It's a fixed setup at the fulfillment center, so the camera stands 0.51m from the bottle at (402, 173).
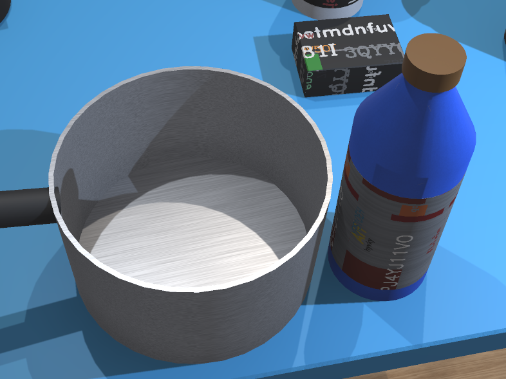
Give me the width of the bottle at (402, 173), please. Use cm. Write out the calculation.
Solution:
Distance = 51.0 cm (given)
Edge pixels: (348, 145), (459, 187)
Size in pixels = √((459 - 348)² + (187 - 145)²) = 119 px
Focal length ≈ 820 px
Real size = distance · size in pixels / focal length = 51.0 · 119 / 820 = 7.4 cm
